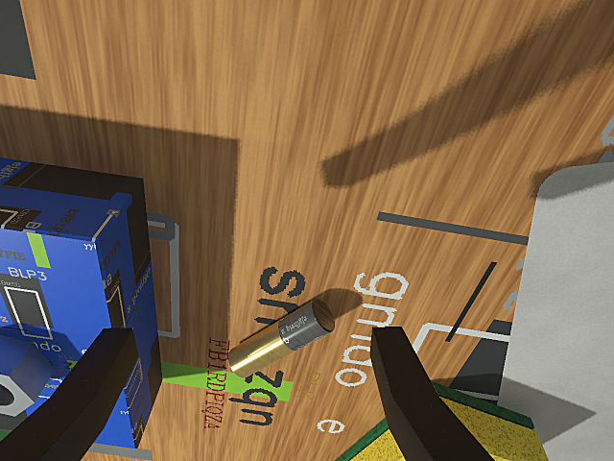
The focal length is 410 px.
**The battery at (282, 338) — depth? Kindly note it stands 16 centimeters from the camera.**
That's 16 centimeters.

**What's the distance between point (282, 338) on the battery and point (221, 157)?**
It comes to 7.4 centimeters.

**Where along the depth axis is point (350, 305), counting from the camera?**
Depth: 16.5 centimeters.

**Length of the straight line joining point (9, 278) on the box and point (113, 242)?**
Straight line: 3.2 centimeters.

